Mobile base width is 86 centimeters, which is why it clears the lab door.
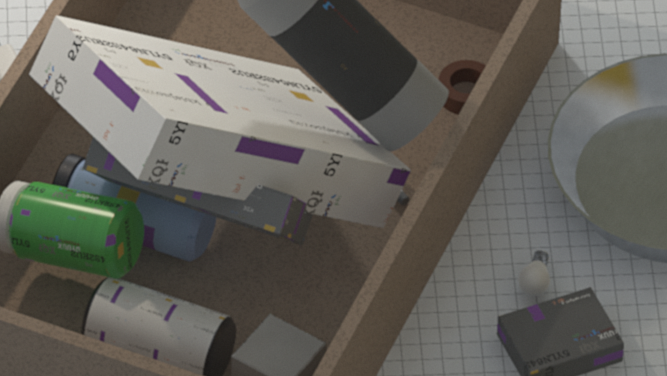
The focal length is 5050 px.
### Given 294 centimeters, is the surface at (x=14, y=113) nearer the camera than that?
No.

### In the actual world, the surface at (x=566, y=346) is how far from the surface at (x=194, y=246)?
34 centimeters.

